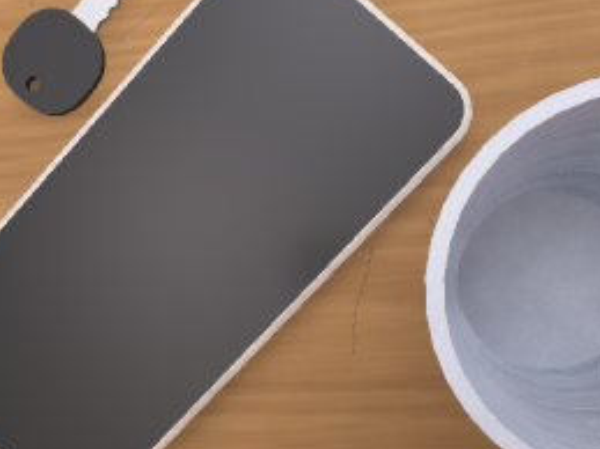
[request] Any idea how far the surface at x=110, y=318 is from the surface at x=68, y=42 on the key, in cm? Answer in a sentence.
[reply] Going straight from the surface at x=68, y=42 on the key to the surface at x=110, y=318 covers 7.4 centimetres.
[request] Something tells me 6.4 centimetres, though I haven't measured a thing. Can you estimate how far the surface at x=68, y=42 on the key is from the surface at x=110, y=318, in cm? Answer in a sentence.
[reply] The vector from the surface at x=68, y=42 on the key to the surface at x=110, y=318 has a length of 7.4 centimetres.
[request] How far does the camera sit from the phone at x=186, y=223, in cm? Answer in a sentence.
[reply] The phone at x=186, y=223 has a depth from the camera of 23.9 centimetres.
